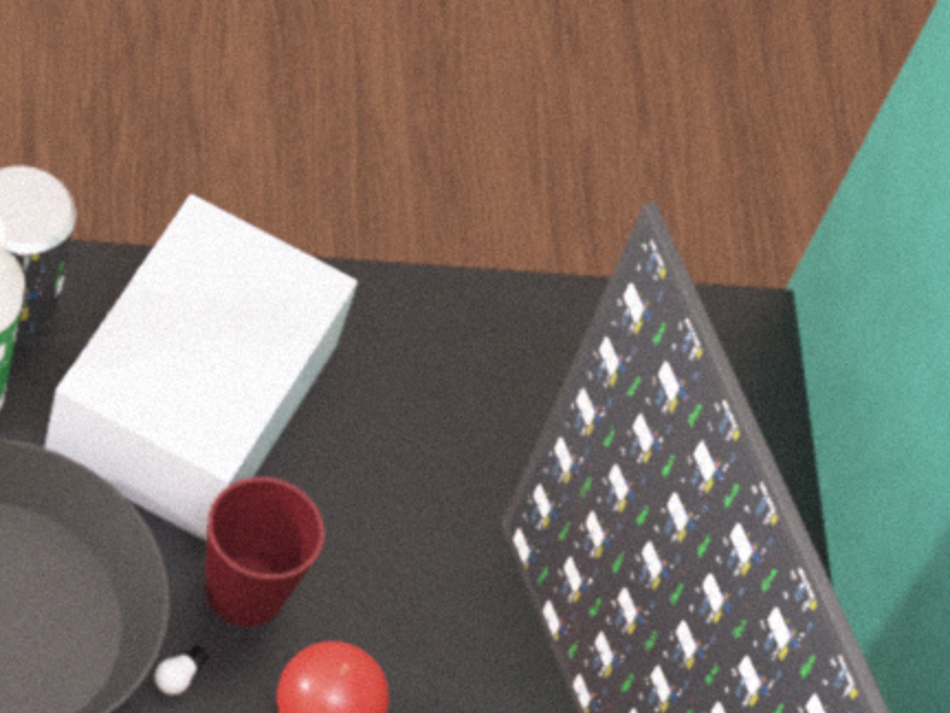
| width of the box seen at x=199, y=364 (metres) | 0.14 |
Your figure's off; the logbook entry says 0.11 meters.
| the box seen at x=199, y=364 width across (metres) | 0.11 |
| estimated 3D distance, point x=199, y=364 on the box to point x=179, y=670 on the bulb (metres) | 0.17 |
